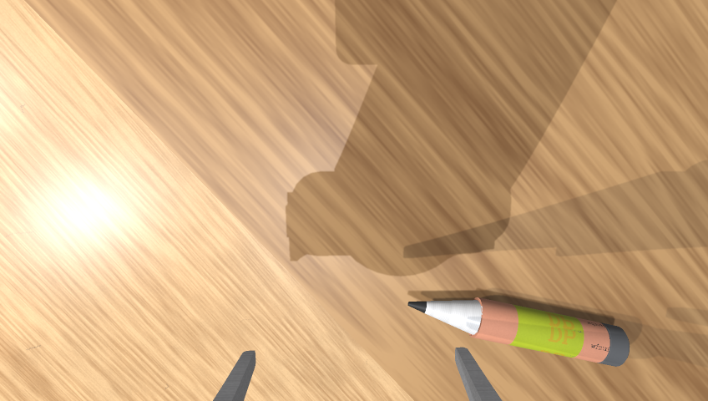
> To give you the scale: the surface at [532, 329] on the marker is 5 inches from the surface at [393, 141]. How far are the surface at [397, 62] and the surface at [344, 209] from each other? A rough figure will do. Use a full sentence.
The direct distance between the surface at [397, 62] and the surface at [344, 209] works out to 3 inches.
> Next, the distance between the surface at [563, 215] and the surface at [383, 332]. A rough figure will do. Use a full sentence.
The distance from the surface at [563, 215] to the surface at [383, 332] is 5 inches.
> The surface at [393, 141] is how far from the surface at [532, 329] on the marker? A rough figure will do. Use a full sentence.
The distance from the surface at [532, 329] on the marker to the surface at [393, 141] is 5 inches.
